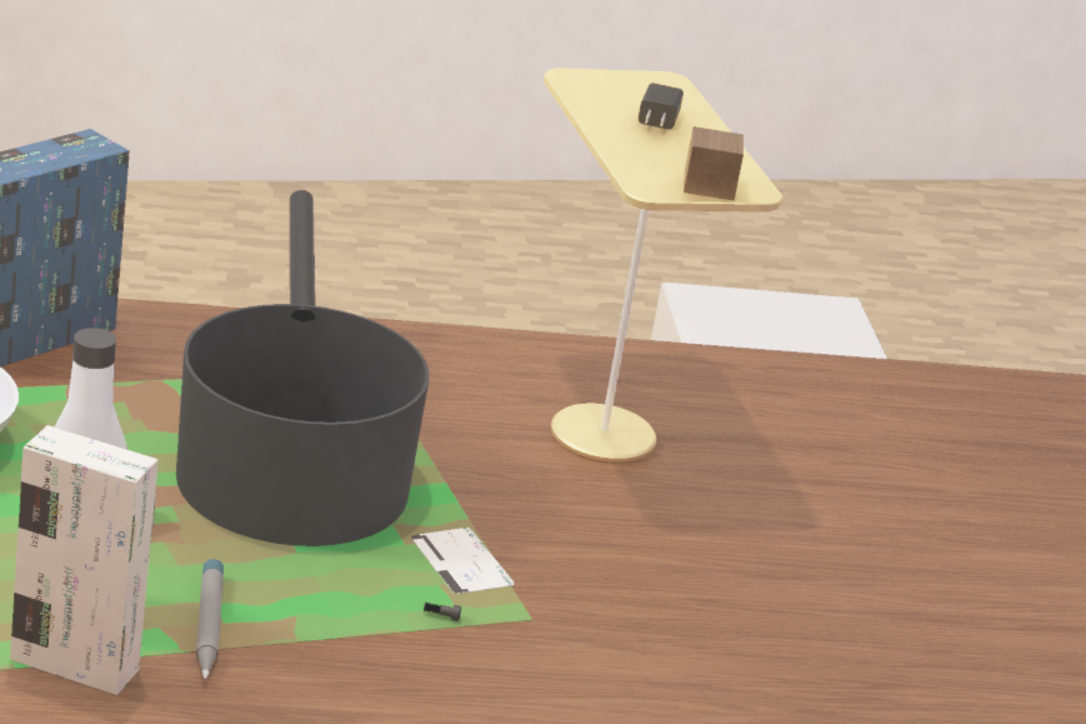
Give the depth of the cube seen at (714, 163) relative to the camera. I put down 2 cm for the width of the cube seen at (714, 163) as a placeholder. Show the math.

True size ≈ 4.3 cm
Endpoints: (686, 159), (740, 168)
Size in pixels = √((740 - 686)² + (168 - 159)²) = 55 px
Focal length ≈ 2570 px
Depth = focal length × true size / size in pixels = 2570 × 4.3 / 55 = 200.9 cm
